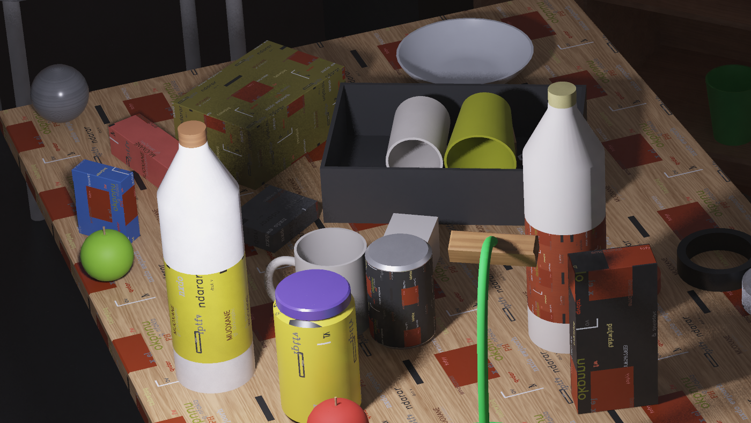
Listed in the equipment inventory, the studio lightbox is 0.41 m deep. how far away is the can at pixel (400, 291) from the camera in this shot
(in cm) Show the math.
True size ≈ 7.2 cm
Opposite edges: (367, 293), (433, 289)
Size in the image = √((433 − 367)² + (293 − 289)²) = 66 px
Focal length ≈ 3140 px
Distance from the camera = focal length × true size ÷ size in the image = 3140 × 7.2 ÷ 66 = 342.5 cm
